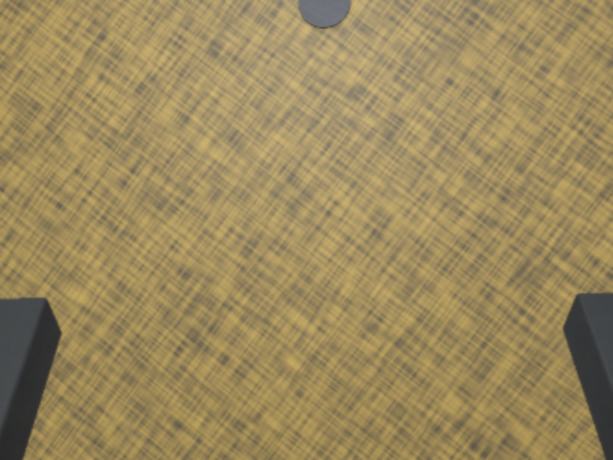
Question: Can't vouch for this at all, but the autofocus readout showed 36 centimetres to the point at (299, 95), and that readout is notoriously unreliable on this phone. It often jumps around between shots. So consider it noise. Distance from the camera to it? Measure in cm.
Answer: around 33.7 centimetres

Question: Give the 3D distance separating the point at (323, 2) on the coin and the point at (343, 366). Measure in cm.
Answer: around 17.6 centimetres

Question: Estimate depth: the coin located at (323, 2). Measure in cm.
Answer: around 33.4 centimetres

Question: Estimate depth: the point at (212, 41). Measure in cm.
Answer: around 34.1 centimetres

